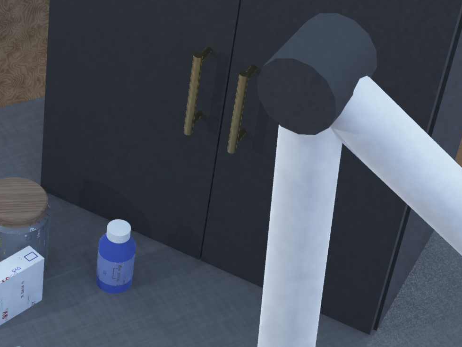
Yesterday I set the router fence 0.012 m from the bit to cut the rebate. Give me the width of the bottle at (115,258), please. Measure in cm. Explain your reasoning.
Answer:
Distance from the camera ≈ 184.4 cm
Endpoints: (98, 254), (134, 258)
Apparent size = √((134 - 98)² + (258 - 254)²) = 36 px
Focal length ≈ 1450 px
Actual size = distance from the camera · apparent size / focal length = 184.4 · 36 / 1450 = 4.6 cm
